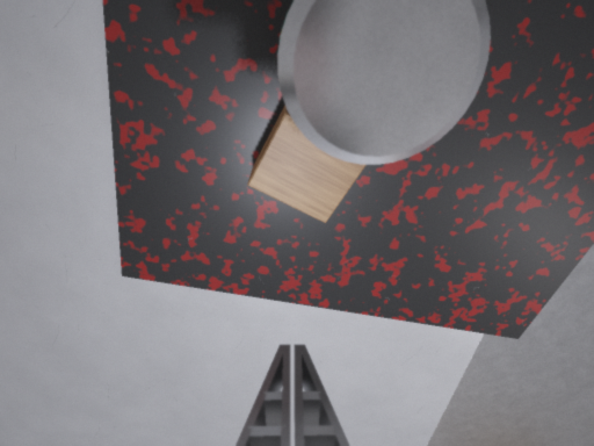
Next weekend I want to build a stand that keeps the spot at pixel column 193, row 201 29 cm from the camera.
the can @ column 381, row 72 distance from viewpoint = 9 cm
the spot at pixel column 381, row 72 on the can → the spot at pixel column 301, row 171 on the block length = 13 cm
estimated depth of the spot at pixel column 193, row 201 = 26 cm
